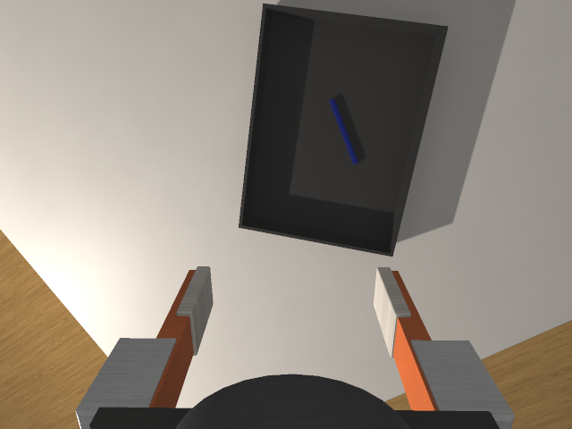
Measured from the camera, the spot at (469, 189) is 18.1 inches away.
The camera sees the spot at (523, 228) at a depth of 18.3 inches.
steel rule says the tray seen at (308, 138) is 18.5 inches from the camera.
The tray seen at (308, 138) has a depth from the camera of 18.5 inches.
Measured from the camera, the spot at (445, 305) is 19.9 inches away.
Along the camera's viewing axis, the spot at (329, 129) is 18.2 inches out.
